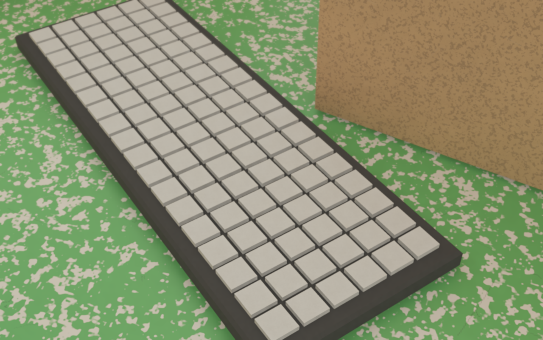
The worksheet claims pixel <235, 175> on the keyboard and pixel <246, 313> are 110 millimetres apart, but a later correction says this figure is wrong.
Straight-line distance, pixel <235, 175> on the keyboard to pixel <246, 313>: 99 millimetres.
